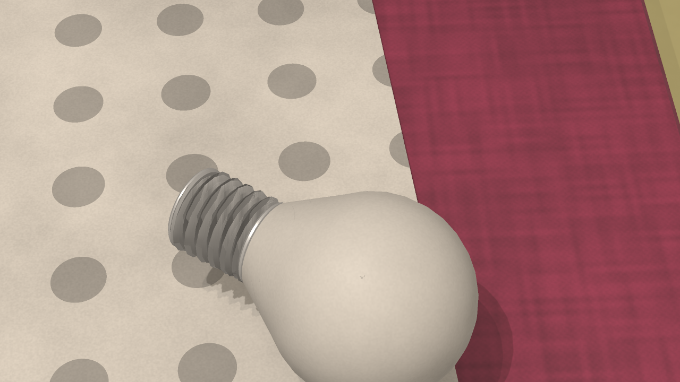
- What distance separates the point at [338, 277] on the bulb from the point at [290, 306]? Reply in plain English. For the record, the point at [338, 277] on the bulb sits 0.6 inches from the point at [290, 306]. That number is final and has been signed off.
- I get 0.6 inches.
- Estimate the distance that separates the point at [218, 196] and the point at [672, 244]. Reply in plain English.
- I get 5.3 inches.
